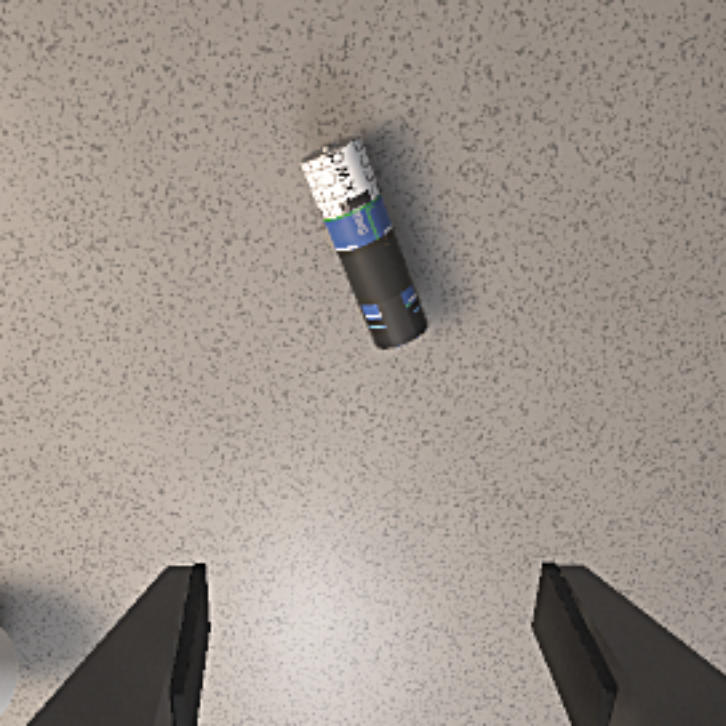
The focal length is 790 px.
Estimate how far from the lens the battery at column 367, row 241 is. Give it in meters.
0.27 m
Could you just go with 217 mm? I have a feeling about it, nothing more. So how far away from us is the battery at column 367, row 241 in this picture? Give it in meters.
0.27 m
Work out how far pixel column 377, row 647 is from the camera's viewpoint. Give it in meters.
0.361 m
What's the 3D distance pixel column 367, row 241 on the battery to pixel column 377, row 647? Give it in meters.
0.197 m
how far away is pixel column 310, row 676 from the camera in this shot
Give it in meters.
0.363 m
